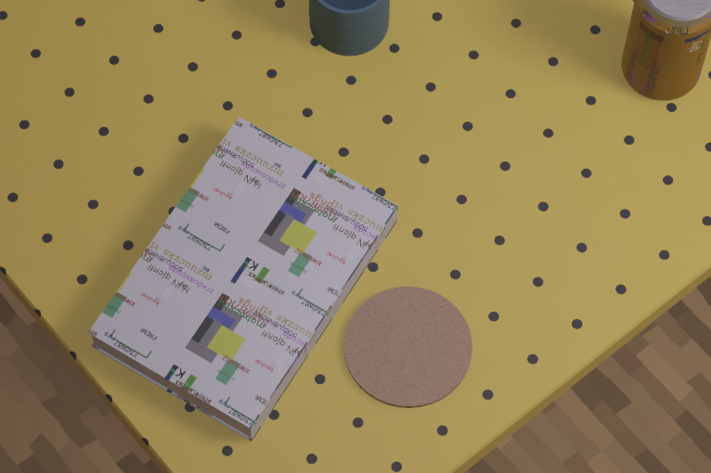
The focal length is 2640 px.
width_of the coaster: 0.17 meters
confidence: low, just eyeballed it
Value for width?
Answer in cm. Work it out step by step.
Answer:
Distance ≈ 209.6 cm
Edge pixels: (343, 347), (471, 347)
Size in the image = 471 − 343 = 128 px
Actual size = distance × size in the image ÷ focal length = 209.6 × 128 ÷ 2640 = 10.2 cm
